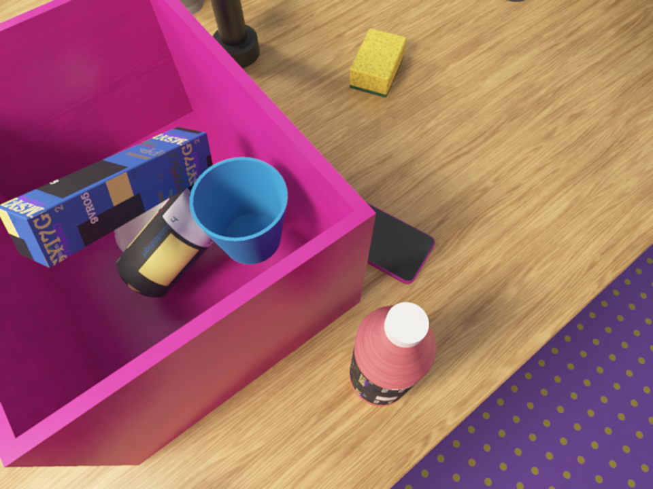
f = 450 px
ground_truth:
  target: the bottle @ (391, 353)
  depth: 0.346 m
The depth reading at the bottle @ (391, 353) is 0.346 m.
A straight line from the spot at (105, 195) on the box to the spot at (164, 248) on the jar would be 0.119 m long.
